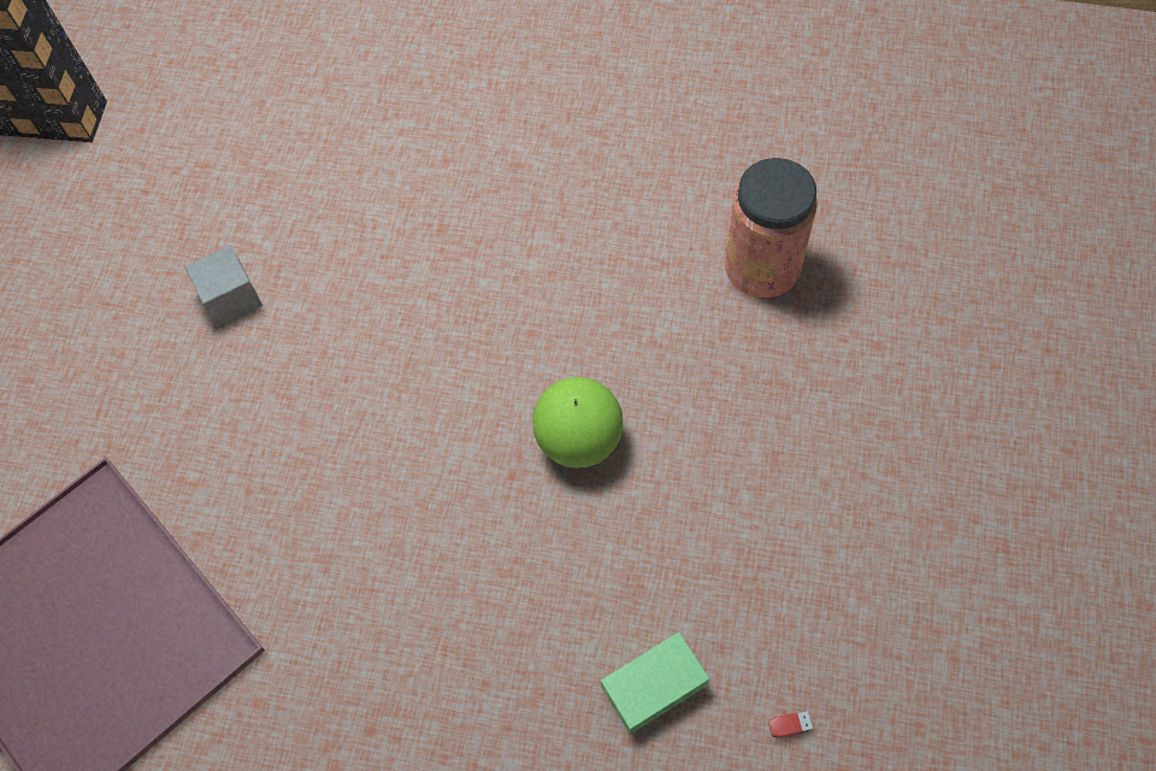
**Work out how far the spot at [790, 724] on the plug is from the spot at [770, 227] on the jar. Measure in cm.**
Approximately 41.4 cm.

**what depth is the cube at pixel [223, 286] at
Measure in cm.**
Approximately 111.3 cm.

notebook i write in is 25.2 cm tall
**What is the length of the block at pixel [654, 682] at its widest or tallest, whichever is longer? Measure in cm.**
Approximately 7.7 cm.

